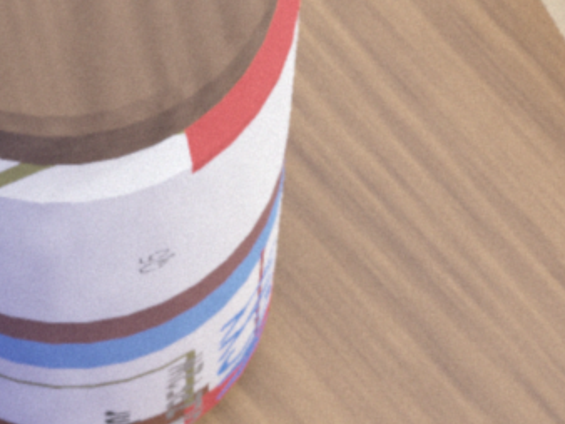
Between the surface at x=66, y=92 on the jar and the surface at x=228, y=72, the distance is 2.2 cm.
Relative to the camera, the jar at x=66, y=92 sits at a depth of 48.7 cm.
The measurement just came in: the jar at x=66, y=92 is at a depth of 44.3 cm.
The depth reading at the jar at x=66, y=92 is 44.3 cm.
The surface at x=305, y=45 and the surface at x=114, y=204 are 13.7 cm apart.
